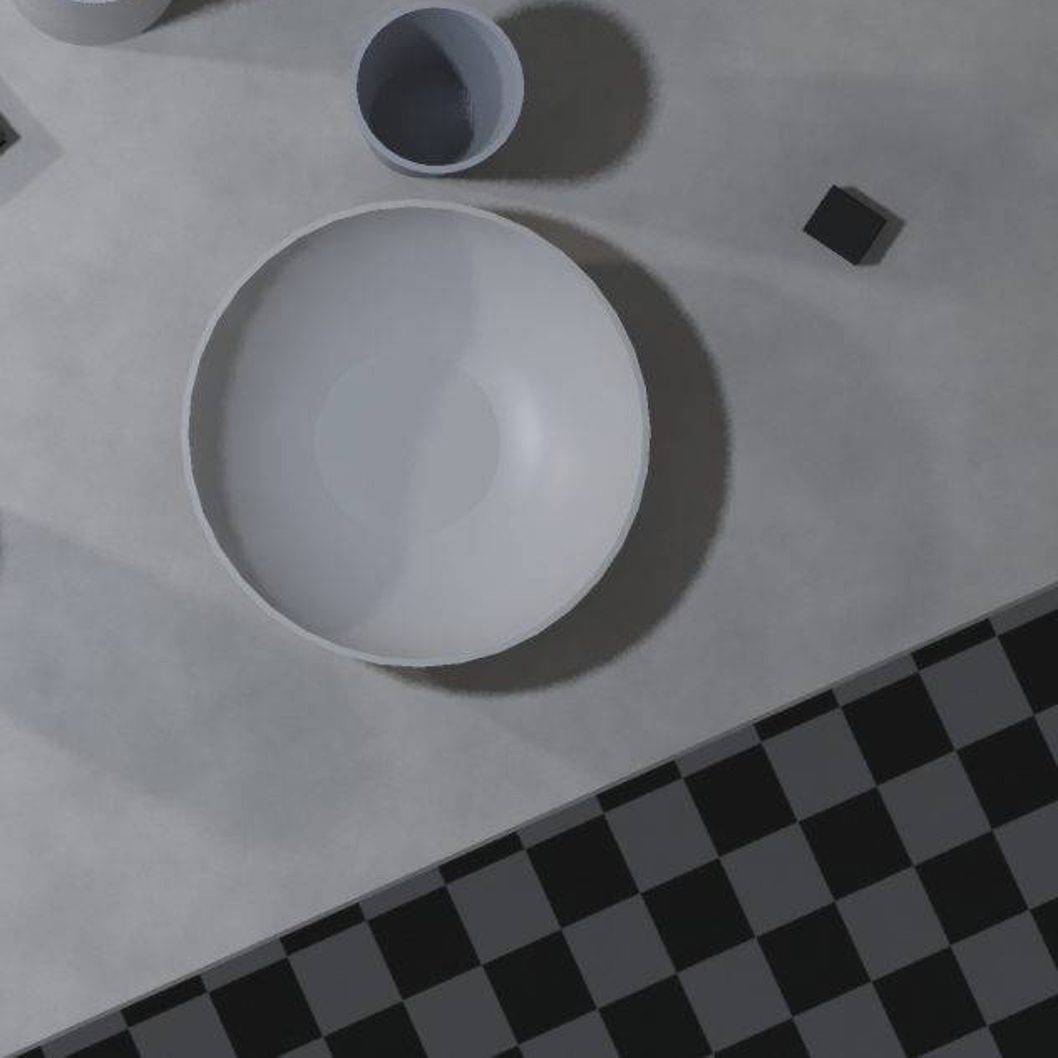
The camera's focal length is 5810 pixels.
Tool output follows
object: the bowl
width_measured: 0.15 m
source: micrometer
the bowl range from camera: 1.91 m.
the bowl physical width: 0.15 m.
